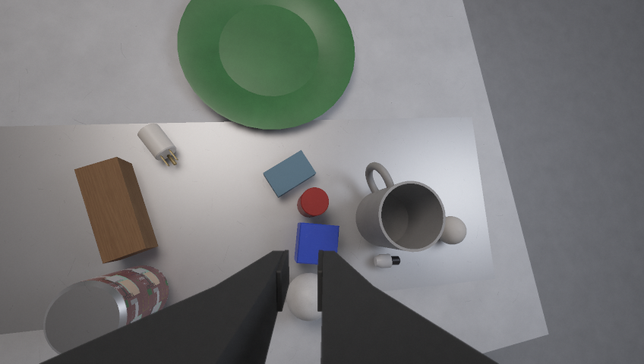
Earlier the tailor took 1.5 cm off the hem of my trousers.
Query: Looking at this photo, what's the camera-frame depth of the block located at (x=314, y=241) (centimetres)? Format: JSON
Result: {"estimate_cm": 38}
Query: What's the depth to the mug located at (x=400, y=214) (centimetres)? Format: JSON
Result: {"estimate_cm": 44.9}
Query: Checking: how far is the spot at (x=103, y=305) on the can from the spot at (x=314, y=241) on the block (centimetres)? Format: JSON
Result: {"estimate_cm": 21.4}
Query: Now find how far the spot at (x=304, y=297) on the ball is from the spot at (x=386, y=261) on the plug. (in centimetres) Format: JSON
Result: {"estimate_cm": 12.5}
